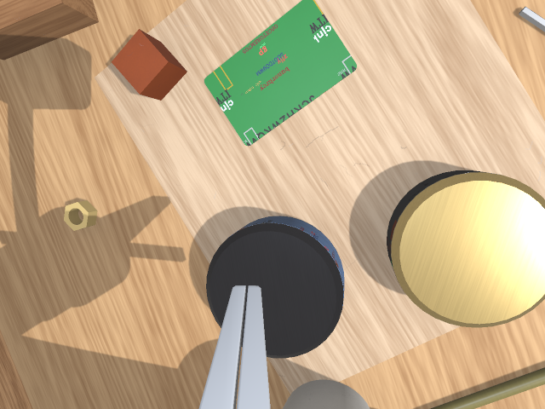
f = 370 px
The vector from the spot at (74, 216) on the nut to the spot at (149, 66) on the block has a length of 129 millimetres.
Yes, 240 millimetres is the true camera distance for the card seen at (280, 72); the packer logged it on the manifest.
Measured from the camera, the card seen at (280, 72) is 240 millimetres away.
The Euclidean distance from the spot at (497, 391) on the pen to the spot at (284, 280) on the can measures 152 millimetres.
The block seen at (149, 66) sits 229 millimetres from the camera.
